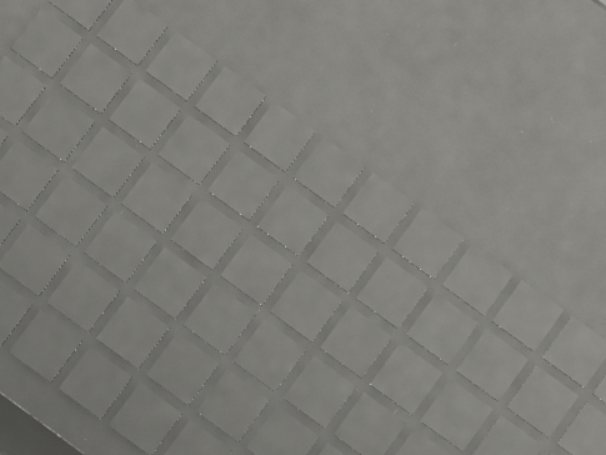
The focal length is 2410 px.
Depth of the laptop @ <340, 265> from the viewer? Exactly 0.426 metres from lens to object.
0.426 metres.
